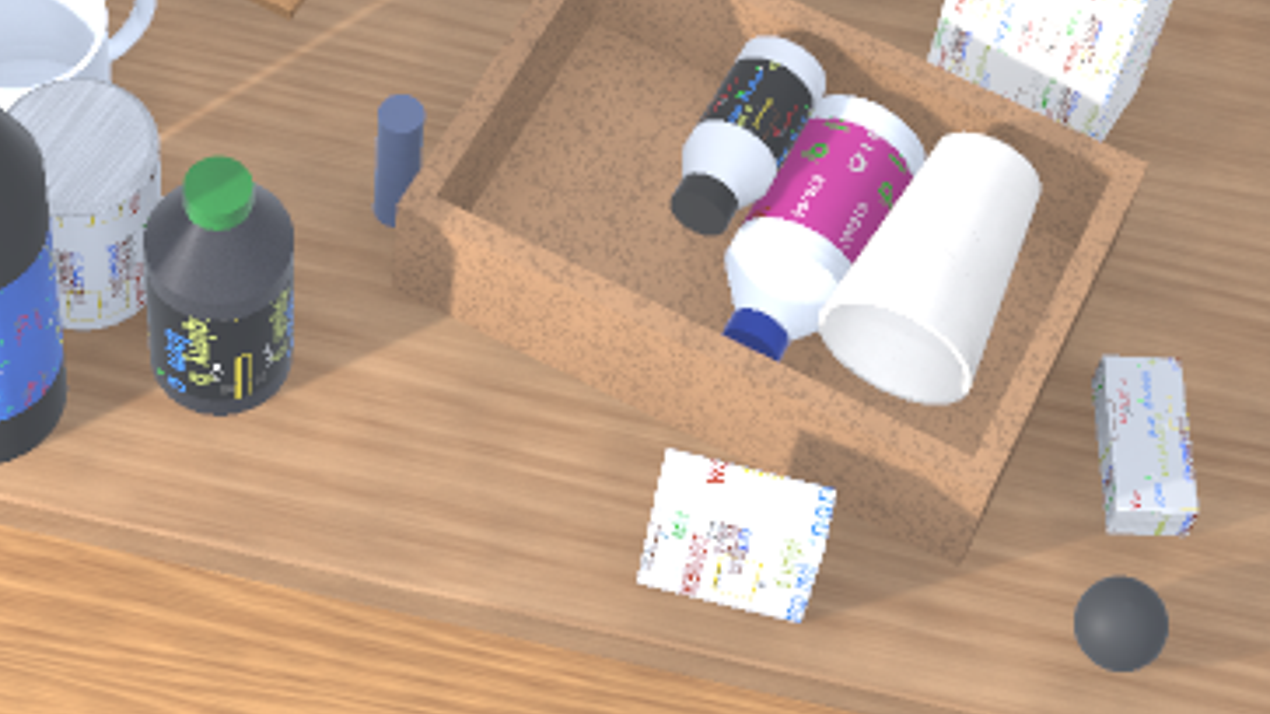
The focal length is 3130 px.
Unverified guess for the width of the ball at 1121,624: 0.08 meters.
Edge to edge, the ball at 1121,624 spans 0.04 meters.
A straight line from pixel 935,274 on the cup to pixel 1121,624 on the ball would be 0.18 meters long.
